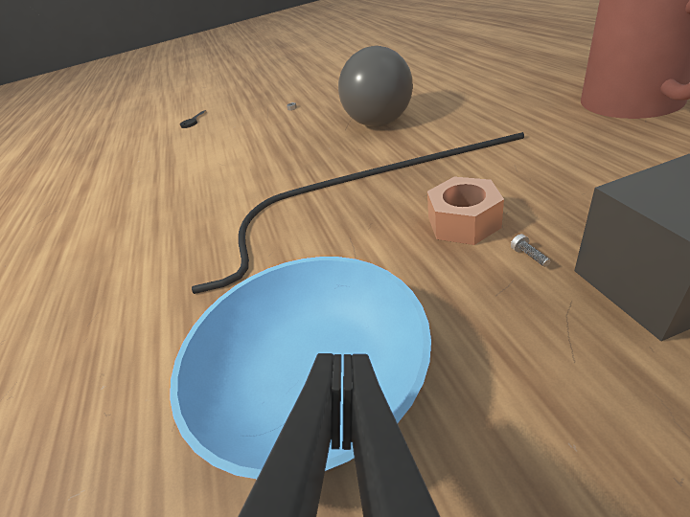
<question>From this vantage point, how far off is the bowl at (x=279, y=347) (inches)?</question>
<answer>Around 7.8 inches</answer>
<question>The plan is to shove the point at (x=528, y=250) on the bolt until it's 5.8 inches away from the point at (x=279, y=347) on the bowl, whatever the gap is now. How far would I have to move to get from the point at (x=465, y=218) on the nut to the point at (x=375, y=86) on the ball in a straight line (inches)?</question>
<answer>Around 6.6 inches</answer>
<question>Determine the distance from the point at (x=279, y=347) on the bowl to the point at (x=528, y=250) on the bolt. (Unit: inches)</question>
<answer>Around 5.4 inches</answer>
